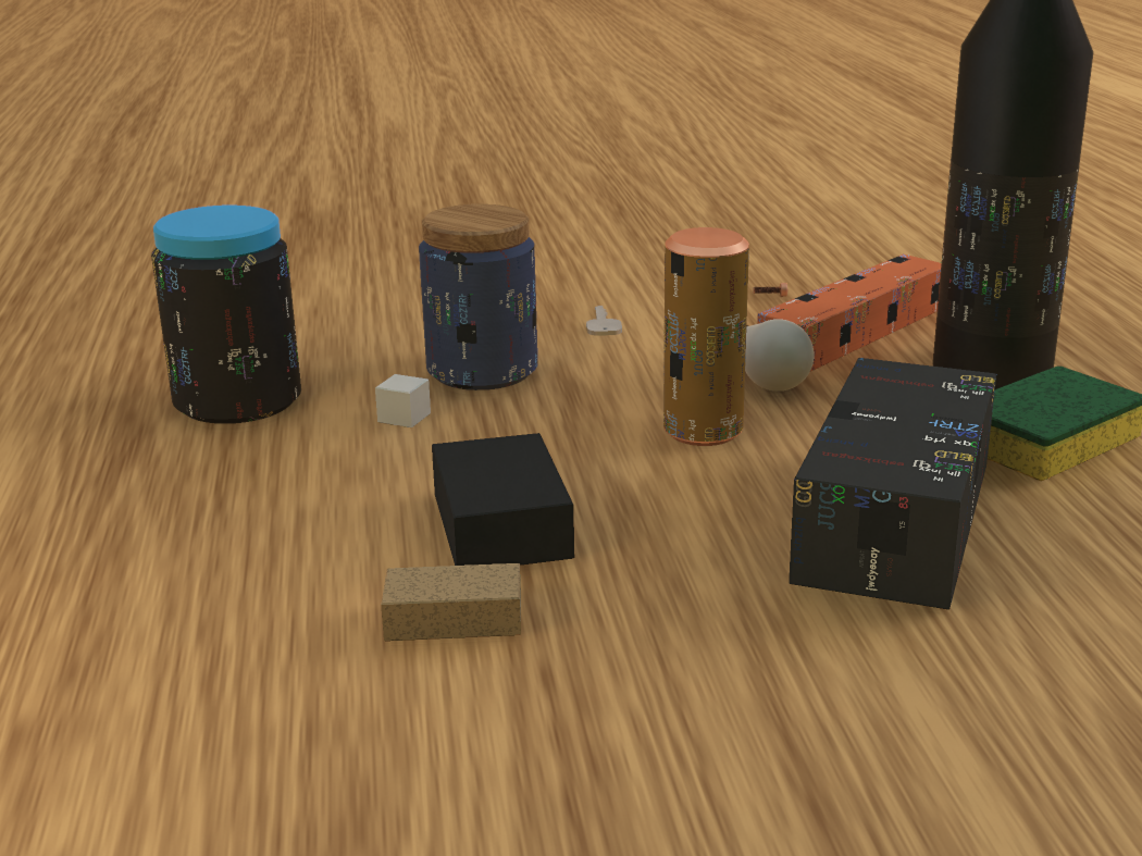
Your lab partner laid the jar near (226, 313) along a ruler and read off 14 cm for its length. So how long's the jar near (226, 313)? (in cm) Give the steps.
Actual size = 14.0 cm (as stated)
So the length is 14.0 cm.
